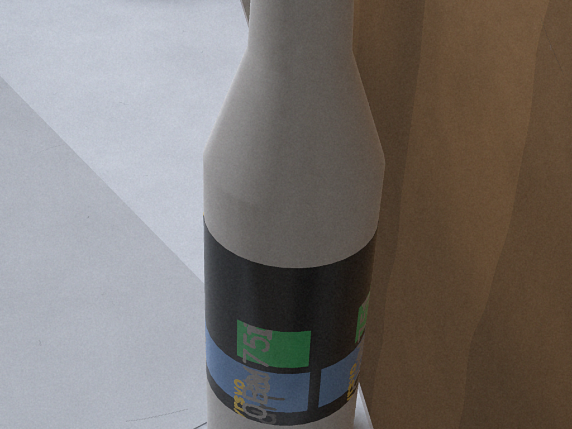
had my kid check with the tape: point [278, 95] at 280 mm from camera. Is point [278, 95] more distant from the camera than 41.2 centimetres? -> No.
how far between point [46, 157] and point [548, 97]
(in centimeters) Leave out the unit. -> 28.6
